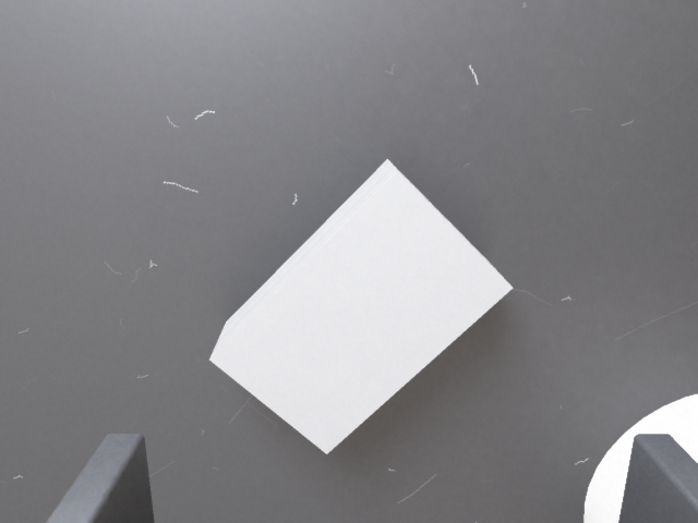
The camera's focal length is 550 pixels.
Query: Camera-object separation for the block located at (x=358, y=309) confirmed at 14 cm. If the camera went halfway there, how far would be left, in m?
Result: 0.07
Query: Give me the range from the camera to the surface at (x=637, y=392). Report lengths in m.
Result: 0.178
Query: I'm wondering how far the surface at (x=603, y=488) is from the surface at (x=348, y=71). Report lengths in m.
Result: 0.155
